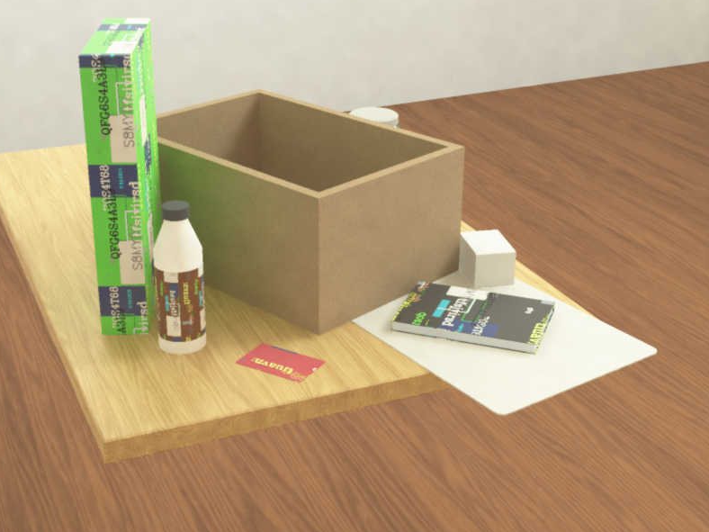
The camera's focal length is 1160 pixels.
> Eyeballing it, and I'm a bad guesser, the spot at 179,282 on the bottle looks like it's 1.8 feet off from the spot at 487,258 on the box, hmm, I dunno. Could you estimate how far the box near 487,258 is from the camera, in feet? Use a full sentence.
The box near 487,258 sits 4.8 feet from the camera.
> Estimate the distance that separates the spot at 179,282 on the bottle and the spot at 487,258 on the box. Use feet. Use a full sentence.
As the crow flies, the spot at 179,282 on the bottle to the spot at 487,258 on the box is 1.3 feet.
